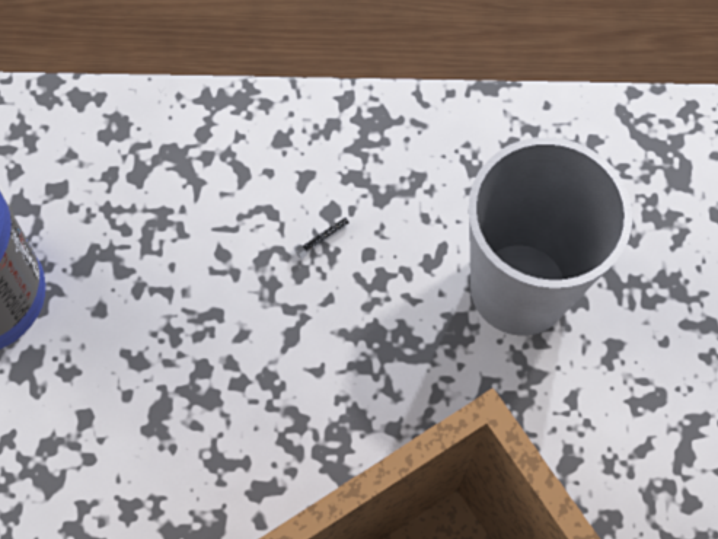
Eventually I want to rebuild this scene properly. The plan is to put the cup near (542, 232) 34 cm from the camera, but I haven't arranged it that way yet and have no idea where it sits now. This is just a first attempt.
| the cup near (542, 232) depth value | 61 cm |
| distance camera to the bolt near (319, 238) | 62 cm |
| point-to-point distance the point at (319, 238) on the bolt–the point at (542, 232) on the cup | 10 cm |
